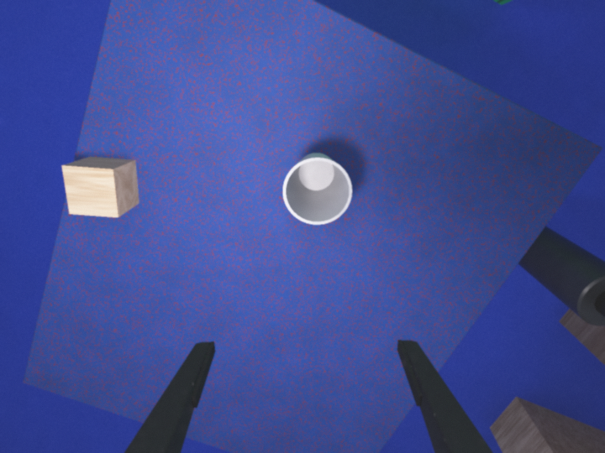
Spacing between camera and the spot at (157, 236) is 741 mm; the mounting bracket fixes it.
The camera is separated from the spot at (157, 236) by 741 mm.
